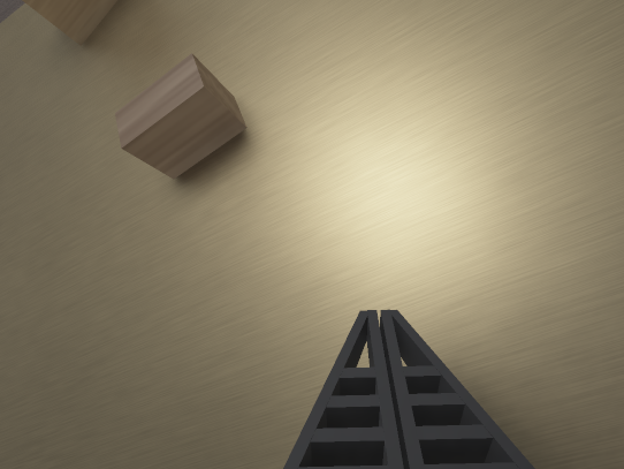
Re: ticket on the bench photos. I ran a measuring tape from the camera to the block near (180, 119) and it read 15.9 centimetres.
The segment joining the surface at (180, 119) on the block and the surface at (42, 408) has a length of 14.1 centimetres.
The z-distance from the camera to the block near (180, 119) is 15.9 centimetres.
